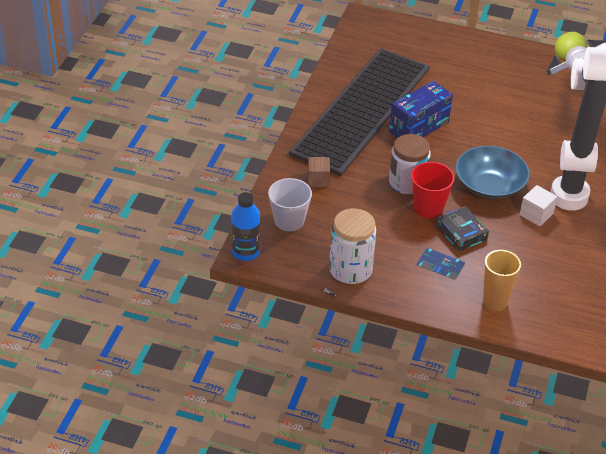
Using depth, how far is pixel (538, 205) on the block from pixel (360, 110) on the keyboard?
The vector from pixel (538, 205) on the block to pixel (360, 110) on the keyboard has a length of 49 cm.
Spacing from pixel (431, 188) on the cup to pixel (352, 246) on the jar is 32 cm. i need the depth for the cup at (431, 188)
In camera coordinates, the cup at (431, 188) has a depth of 273 cm.
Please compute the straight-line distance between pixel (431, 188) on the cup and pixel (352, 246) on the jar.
Measured in 3D, the distance from pixel (431, 188) on the cup to pixel (352, 246) on the jar is 32 cm.
